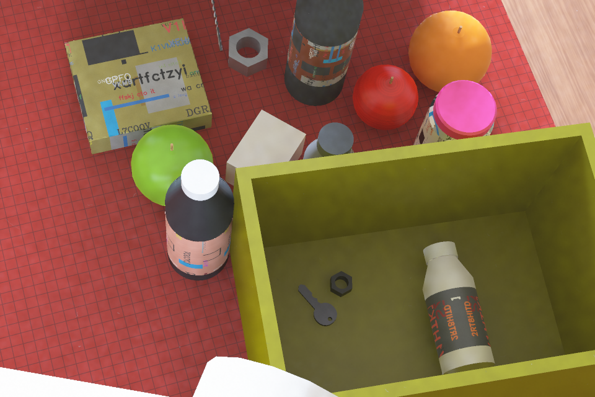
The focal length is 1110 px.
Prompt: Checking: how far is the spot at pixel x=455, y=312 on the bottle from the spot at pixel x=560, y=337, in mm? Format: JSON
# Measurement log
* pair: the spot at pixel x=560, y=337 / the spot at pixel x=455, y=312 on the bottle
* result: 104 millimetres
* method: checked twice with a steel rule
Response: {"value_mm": 104}

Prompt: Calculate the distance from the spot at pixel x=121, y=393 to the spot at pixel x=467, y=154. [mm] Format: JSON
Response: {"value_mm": 330}

